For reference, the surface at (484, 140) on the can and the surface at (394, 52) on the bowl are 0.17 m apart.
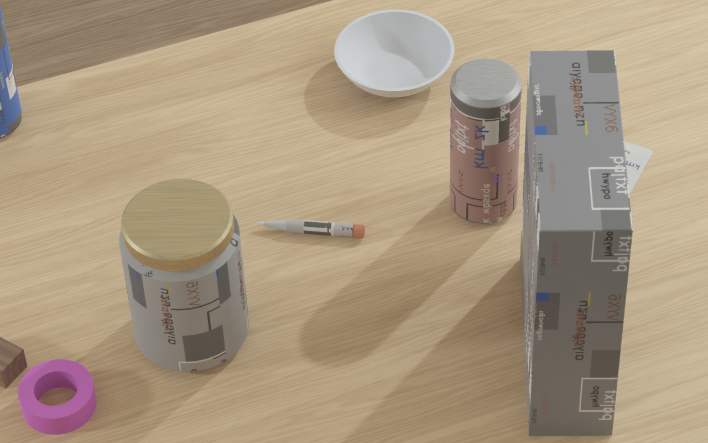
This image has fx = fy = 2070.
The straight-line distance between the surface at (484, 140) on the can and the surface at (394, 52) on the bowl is 0.17 m.
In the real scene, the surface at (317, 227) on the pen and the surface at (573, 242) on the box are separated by 0.24 m, point to point.
